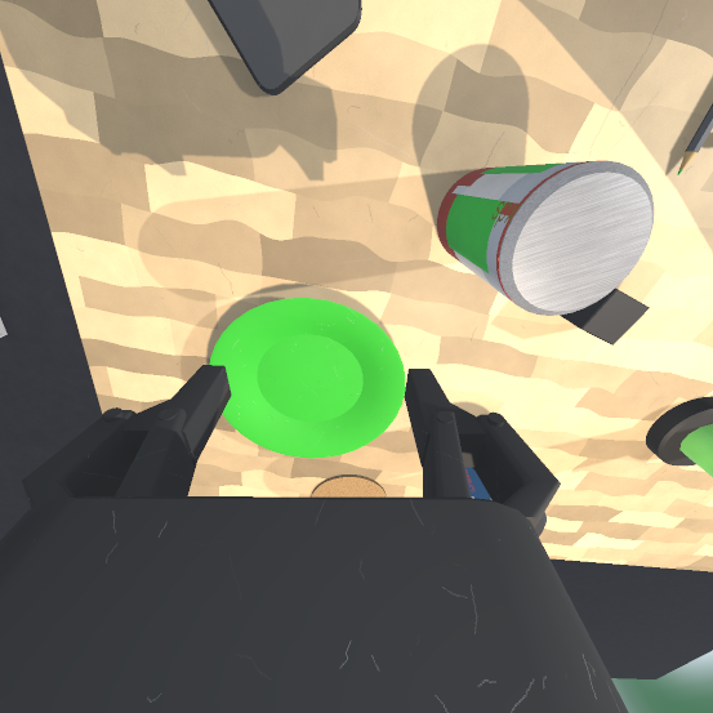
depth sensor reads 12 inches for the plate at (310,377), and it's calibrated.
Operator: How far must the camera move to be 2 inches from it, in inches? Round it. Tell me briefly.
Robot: That comes to 10 inches.
